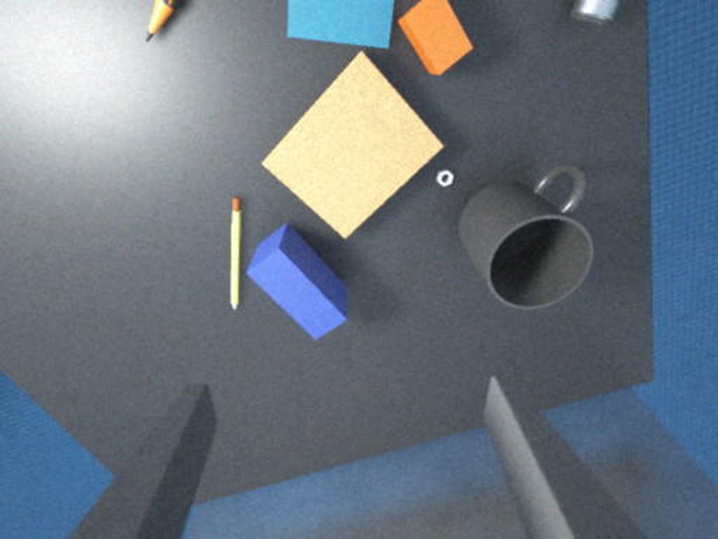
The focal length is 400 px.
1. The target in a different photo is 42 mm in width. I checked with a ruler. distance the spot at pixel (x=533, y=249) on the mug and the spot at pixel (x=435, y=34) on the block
229 mm.
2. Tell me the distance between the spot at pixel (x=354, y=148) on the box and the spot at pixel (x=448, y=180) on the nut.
100 mm.
